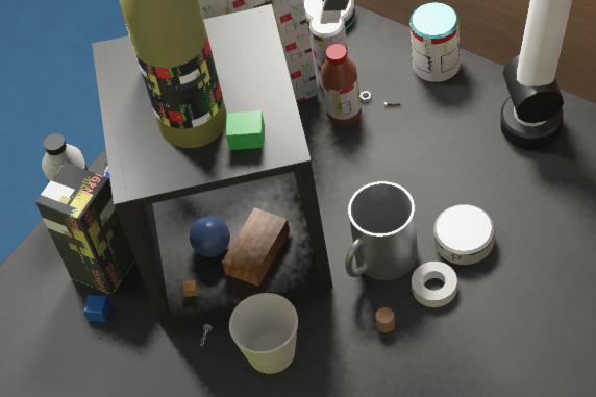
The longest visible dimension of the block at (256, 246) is 10 cm.
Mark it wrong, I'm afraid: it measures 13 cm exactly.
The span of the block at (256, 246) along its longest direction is 13 cm.
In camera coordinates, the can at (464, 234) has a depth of 236 cm.
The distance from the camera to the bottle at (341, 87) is 249 cm.
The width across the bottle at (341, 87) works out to 6 cm.
